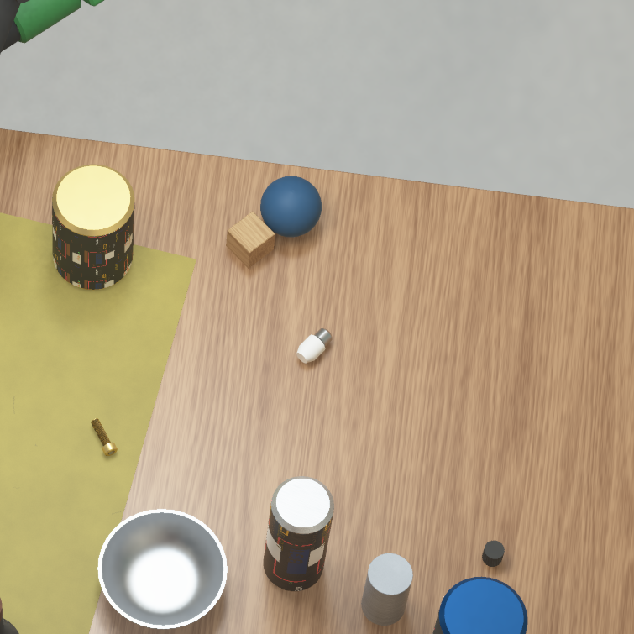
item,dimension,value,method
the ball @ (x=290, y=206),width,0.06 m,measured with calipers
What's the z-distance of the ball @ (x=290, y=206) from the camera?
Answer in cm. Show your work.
Actual size = 6.0 cm, as given
Endpoints: (269, 227), (312, 185)
Apparent size = sqrt((312 - 269)^2 + (227 - 185)^2) = 60 px
Focal length: about 3100 px
Depth = focal length * actual size / apparent size = 3100 * 6.0 / 60 = 310.0 cm
